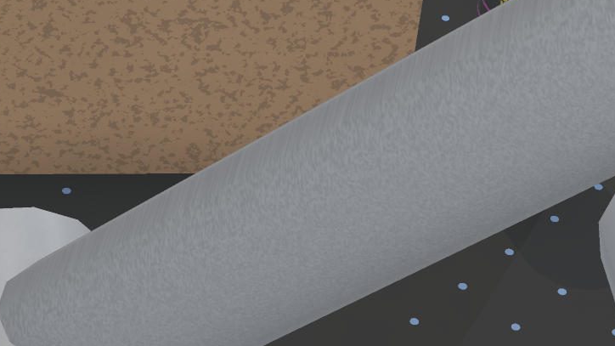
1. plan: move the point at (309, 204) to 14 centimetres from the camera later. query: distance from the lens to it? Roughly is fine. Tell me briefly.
Roughly 74 centimetres.
